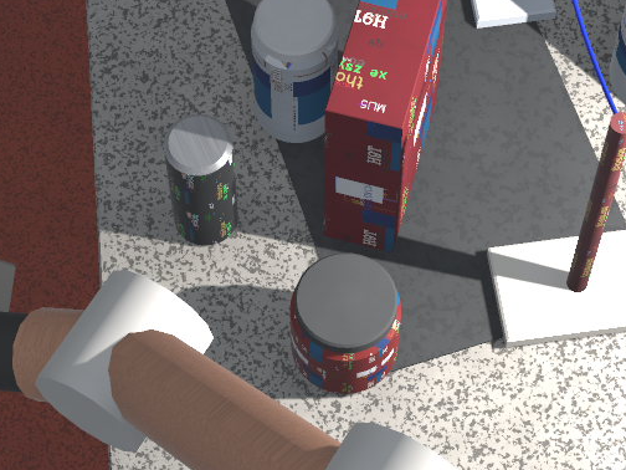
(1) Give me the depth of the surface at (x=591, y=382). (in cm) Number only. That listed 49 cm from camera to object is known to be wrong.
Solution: 159.5
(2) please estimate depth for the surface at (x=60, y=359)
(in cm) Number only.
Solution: 132.3
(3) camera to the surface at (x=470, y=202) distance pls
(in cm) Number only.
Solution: 166
